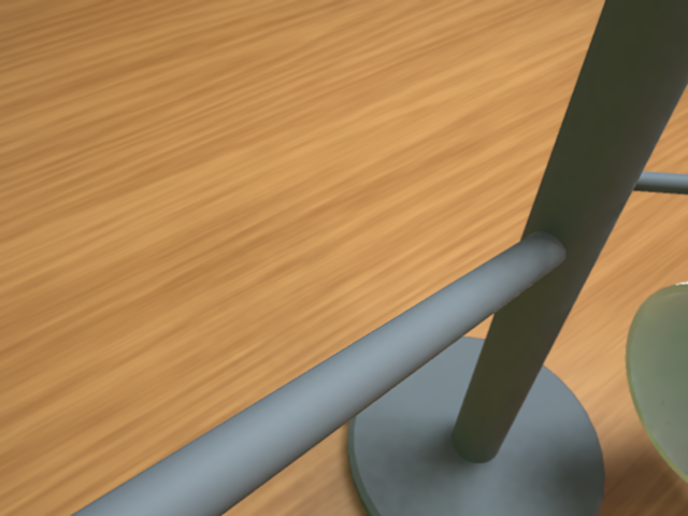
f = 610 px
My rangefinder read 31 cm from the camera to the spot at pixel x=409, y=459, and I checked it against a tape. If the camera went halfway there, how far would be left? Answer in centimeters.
15.5 cm
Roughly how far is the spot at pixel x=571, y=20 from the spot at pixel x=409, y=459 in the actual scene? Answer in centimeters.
approximately 51.9 cm
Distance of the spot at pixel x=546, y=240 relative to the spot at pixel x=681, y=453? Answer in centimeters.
approximately 11.7 cm
